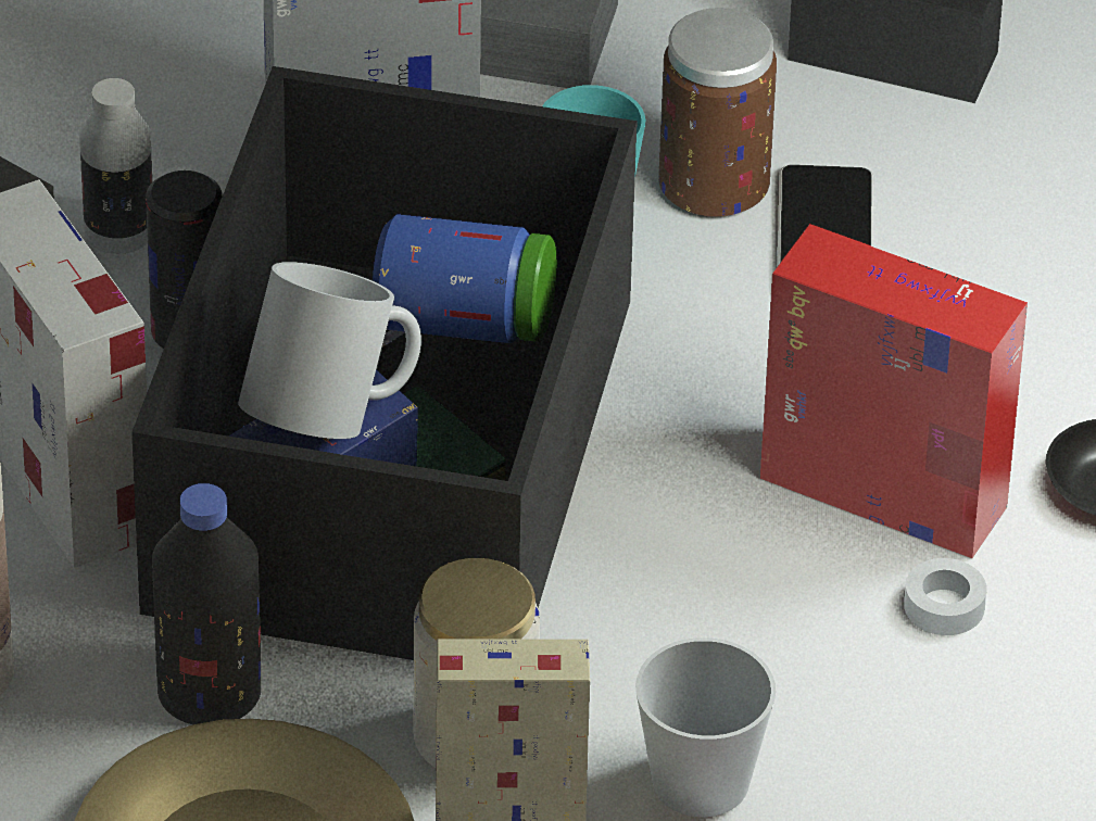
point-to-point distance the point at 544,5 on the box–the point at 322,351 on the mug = 0.56 m
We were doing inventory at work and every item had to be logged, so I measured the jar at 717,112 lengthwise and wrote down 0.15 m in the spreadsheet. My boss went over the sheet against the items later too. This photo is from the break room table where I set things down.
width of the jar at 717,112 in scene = 0.08 m
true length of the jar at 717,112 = 0.15 m
